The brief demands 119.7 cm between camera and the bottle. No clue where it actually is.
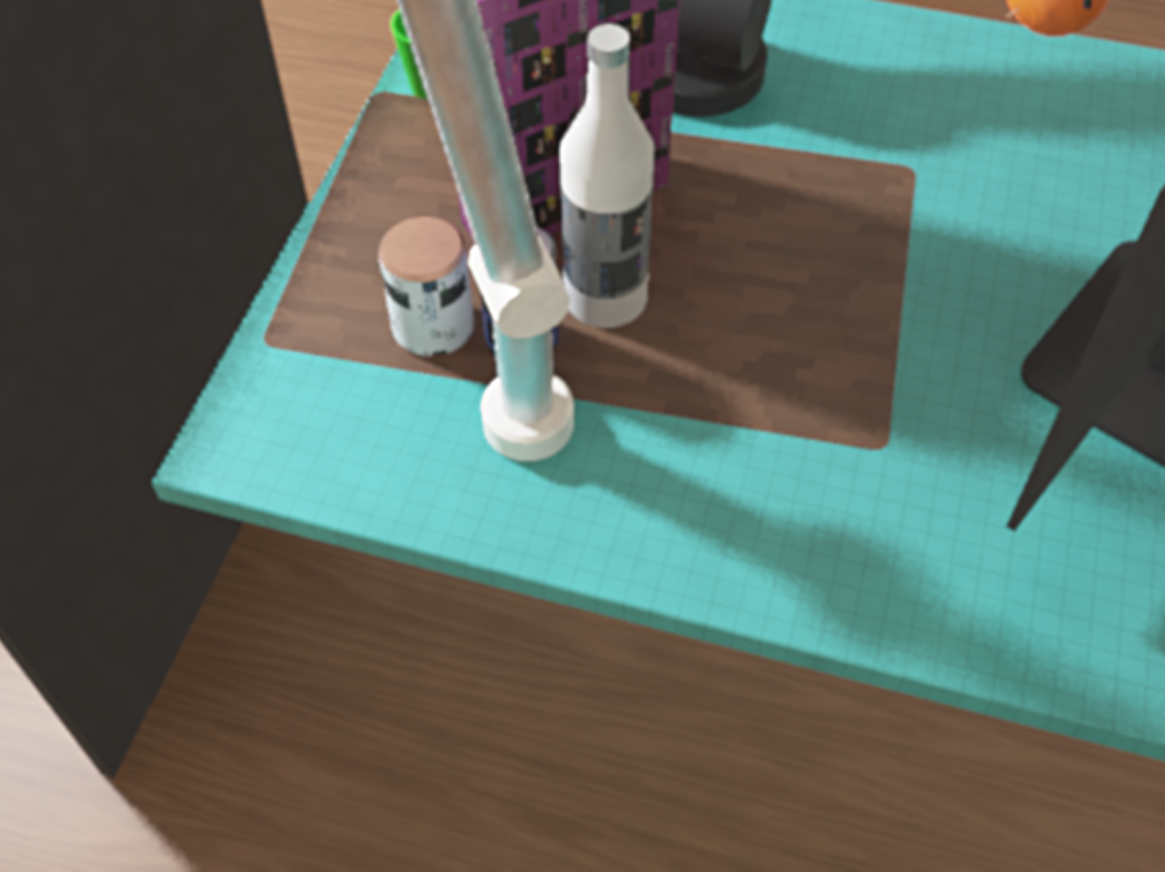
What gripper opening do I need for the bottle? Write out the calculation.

Depth ≈ 114.2 cm
Opposite edges: (562, 176), (652, 176)
Size in pixels = 652 - 562 = 90 px
Focal length ≈ 1400 px
Physical size = depth × size in pixels / focal length = 114.2 × 90 / 1400 = 7.3 cm
